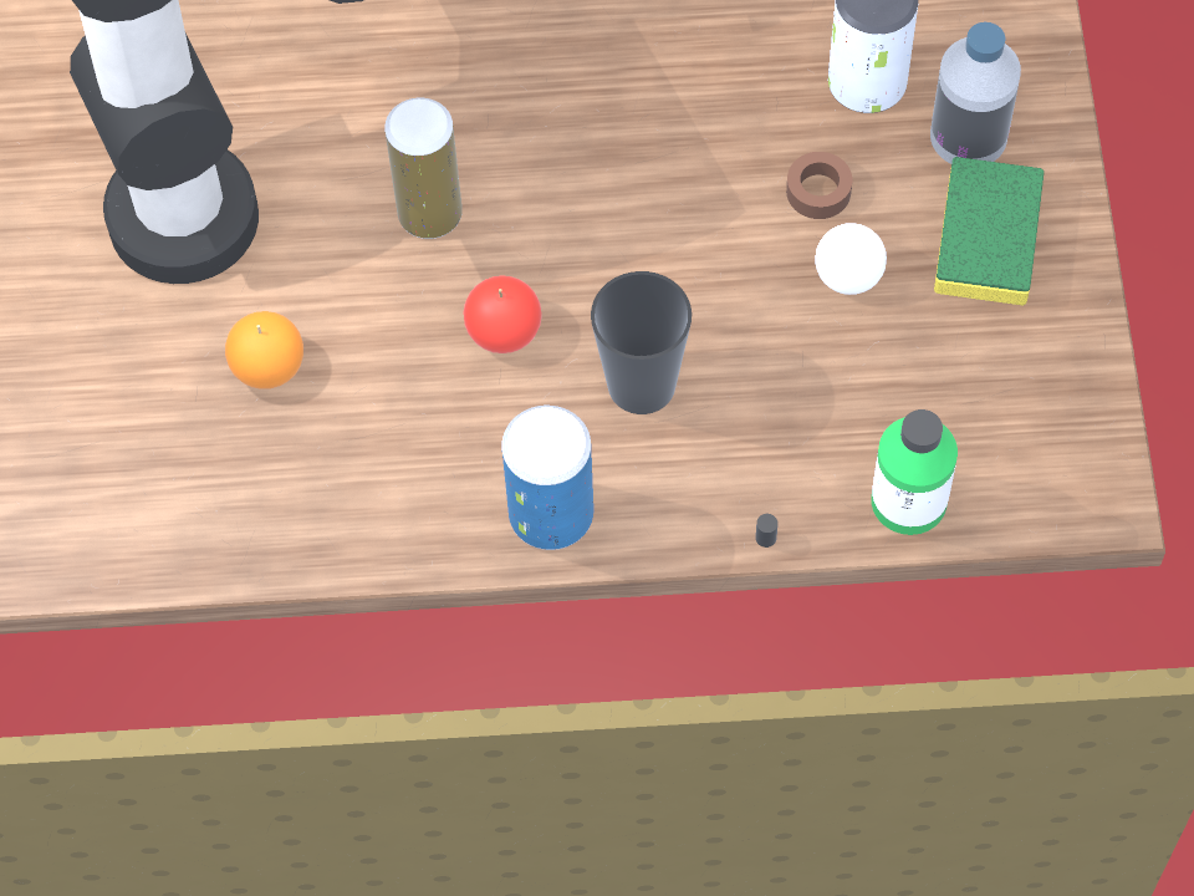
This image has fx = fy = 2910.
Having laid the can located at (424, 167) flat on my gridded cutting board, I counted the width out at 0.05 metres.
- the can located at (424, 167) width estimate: 0.05 metres
